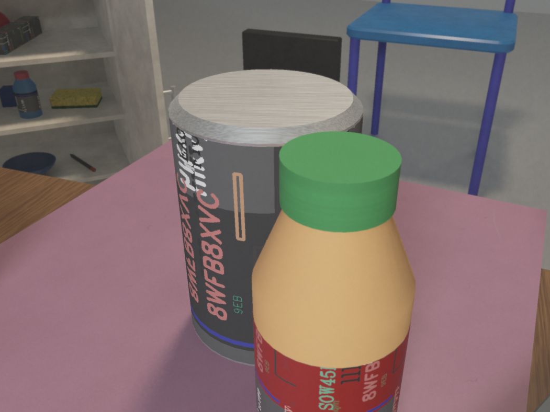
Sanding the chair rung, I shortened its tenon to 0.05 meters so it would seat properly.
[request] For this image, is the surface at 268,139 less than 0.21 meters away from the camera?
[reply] Yes
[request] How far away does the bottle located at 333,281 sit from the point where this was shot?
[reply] The bottle located at 333,281 sits about 0.13 meters away.
